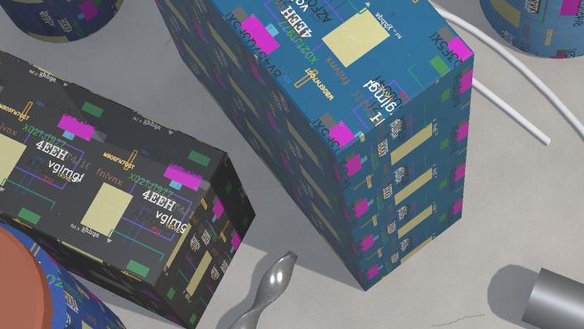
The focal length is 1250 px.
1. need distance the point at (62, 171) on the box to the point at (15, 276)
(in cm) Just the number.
8
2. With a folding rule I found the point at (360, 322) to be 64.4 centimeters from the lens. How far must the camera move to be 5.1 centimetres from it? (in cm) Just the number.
59.3
